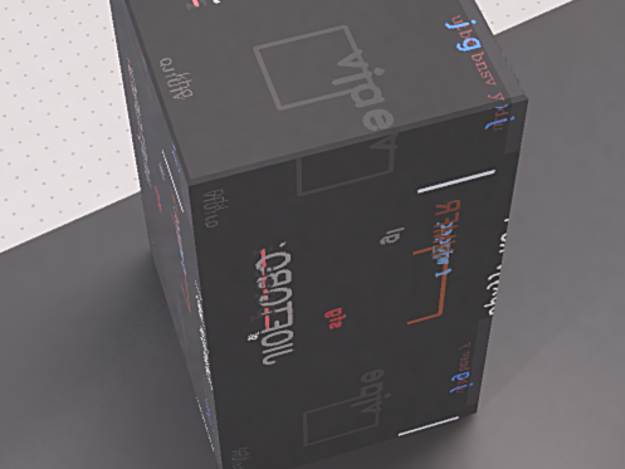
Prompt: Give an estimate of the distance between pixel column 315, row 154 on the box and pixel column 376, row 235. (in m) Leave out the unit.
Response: 0.034

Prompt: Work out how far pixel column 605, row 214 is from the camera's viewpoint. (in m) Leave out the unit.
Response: 0.419

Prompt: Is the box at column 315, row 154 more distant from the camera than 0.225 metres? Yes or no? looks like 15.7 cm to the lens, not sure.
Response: yes

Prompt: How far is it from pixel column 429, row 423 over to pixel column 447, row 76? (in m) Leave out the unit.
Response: 0.122

